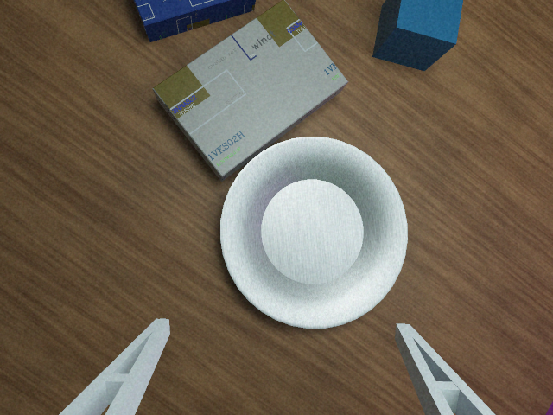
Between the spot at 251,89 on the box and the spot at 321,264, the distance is 0.176 m.
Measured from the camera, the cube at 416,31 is 0.367 m away.
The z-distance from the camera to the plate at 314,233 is 0.392 m.
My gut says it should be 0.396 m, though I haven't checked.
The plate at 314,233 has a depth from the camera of 0.392 m.
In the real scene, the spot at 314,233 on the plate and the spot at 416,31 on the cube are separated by 0.205 m, point to point.
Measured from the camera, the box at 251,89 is 0.37 m away.
